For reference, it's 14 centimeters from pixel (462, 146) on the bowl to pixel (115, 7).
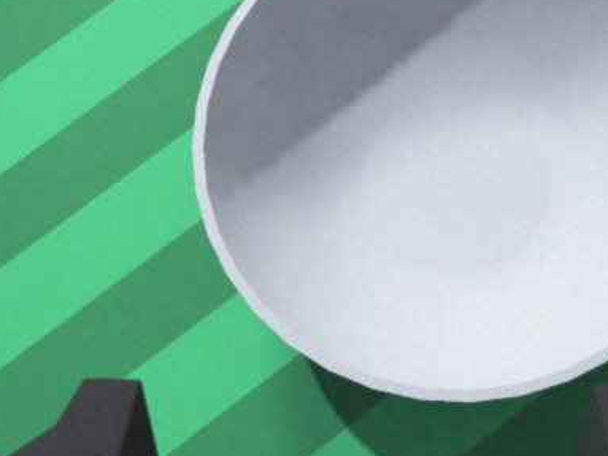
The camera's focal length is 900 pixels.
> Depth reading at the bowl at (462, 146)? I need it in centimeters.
30.6
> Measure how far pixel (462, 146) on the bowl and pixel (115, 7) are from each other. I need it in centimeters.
14
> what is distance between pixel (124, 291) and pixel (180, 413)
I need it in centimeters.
4.7
